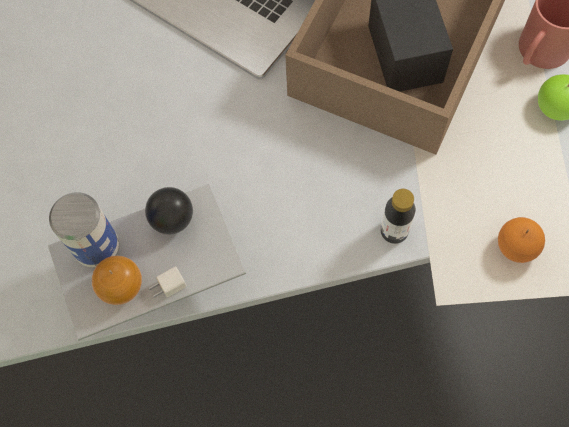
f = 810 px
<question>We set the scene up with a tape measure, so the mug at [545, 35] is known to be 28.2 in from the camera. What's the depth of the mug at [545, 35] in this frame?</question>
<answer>28.2 in</answer>
